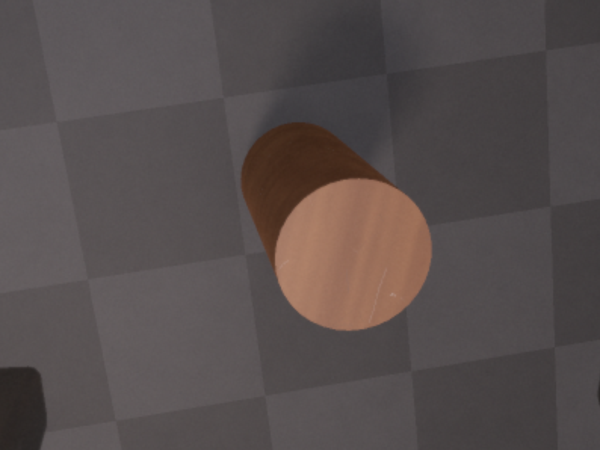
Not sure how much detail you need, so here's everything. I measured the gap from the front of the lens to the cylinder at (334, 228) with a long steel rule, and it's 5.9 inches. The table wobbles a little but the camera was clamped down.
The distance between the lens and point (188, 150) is 8.1 inches.
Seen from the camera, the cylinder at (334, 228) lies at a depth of 5.9 inches.
